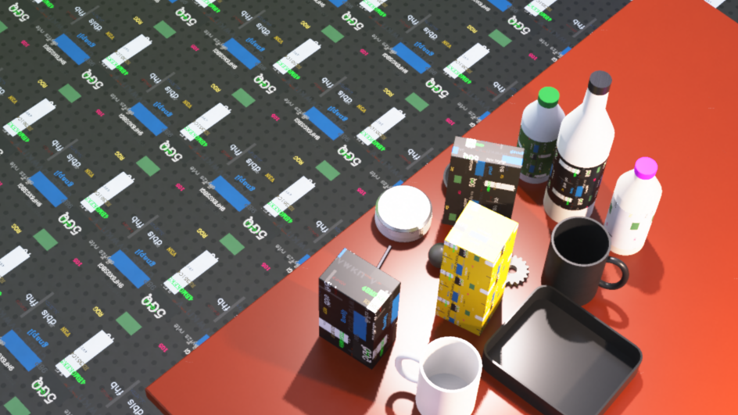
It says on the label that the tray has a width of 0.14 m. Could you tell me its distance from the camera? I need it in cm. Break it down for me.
Real size = 14.0 cm, as given
Opposite edges: (508, 319), (615, 399)
Size in pixels = sqrt((615 - 508)**2 + (399 - 319)**2) = 134 px
Focal length ~ 1390 px
Depth = focal length * real size / size in pixels = 1390 * 14.0 / 134 = 145.2 cm
